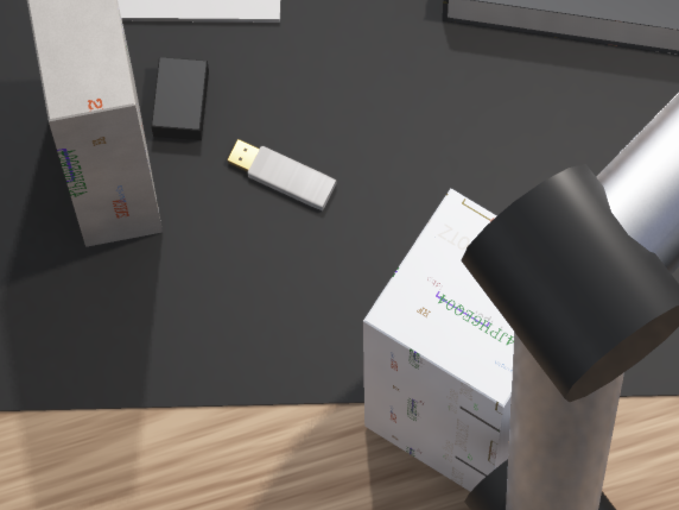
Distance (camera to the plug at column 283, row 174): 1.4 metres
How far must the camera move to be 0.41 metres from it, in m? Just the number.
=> 0.99
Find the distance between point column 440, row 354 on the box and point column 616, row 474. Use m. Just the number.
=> 0.19
